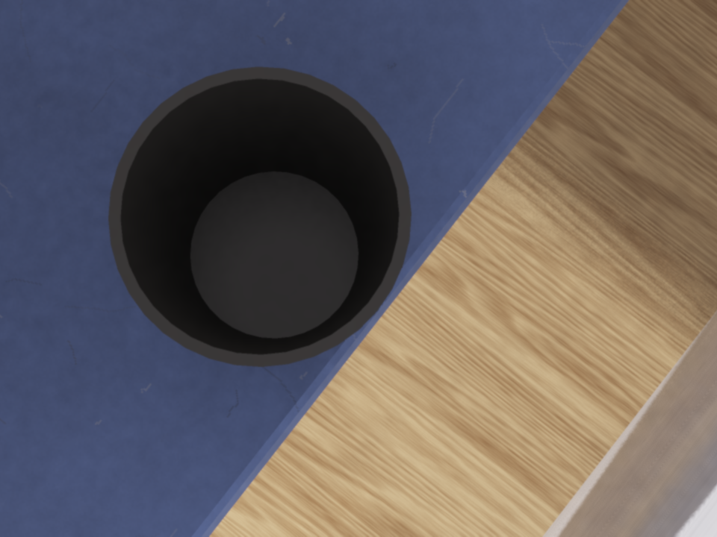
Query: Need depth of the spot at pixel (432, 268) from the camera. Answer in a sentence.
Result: In camera coordinates, the spot at pixel (432, 268) has a depth of 138 centimetres.
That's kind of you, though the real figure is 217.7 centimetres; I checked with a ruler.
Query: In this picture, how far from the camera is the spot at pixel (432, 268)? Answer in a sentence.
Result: The distance from the camera to the spot at pixel (432, 268) is 217.7 centimetres.
